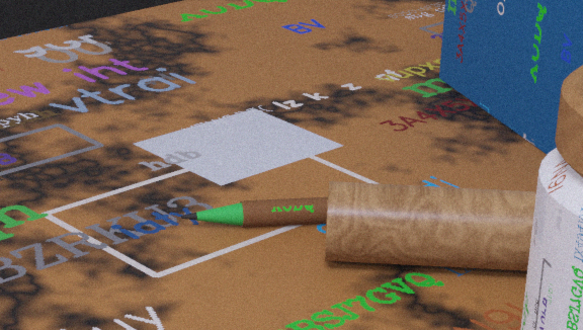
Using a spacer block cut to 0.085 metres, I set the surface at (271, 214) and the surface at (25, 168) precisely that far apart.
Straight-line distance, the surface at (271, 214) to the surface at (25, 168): 0.085 metres.
